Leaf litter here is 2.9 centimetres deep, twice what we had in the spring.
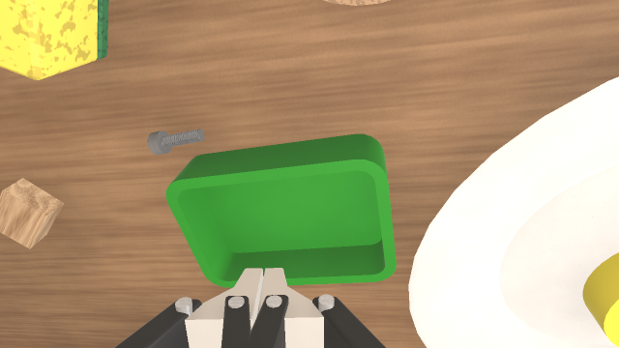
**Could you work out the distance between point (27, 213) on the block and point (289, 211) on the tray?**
15.3 centimetres

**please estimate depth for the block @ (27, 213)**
19.3 centimetres

